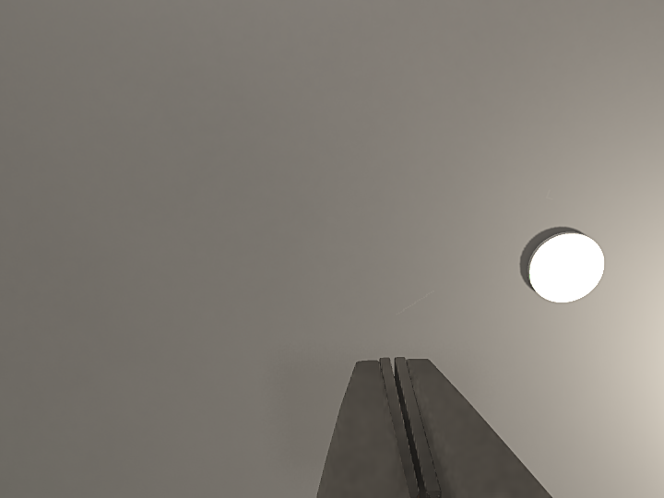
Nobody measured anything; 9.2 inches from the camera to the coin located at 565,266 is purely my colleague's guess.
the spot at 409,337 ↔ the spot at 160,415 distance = 3.8 inches
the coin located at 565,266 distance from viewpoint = 7.6 inches
